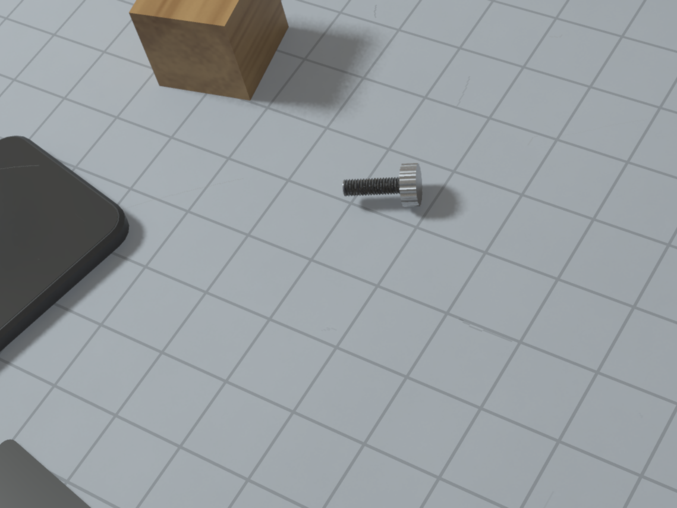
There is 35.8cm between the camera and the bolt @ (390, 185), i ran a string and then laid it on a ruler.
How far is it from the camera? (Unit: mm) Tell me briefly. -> The camera sees the bolt @ (390, 185) at a depth of 358 mm.
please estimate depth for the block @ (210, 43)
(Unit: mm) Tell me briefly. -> In camera coordinates, the block @ (210, 43) has a depth of 380 mm.
